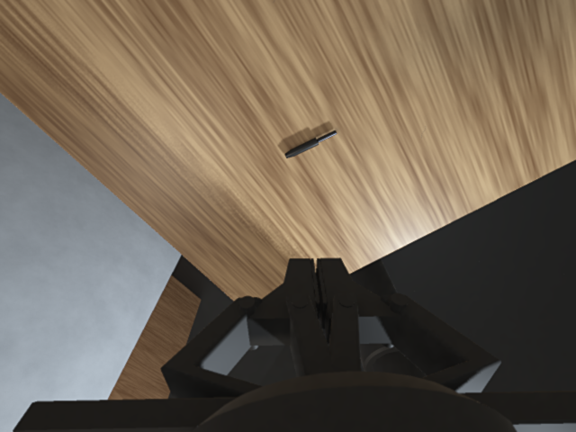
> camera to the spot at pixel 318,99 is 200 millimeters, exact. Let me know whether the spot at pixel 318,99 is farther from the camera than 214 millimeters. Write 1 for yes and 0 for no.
0
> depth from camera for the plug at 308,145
Approx. 210 millimeters
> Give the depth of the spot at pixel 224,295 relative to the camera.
Approx. 1379 millimeters
